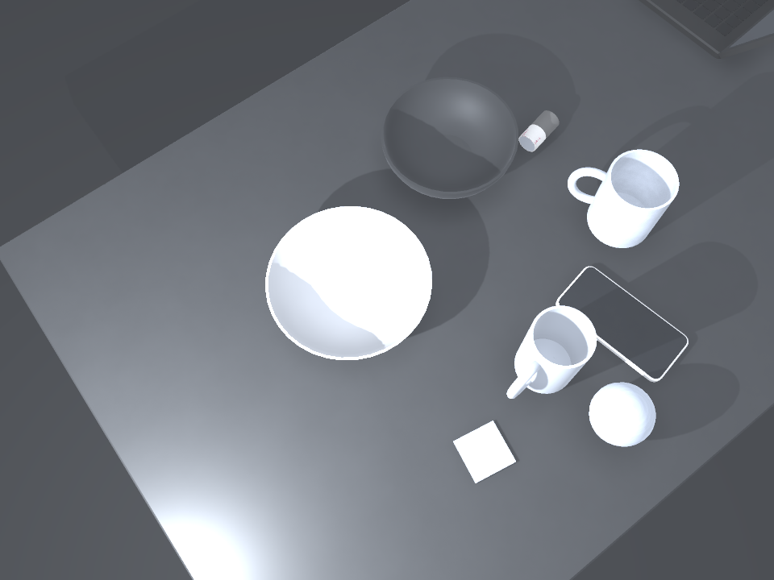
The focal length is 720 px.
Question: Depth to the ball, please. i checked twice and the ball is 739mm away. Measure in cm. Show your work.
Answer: Depth ≈ 73.9 cm (from the question)
No estimate is needed, so the answer is 73.9 cm.
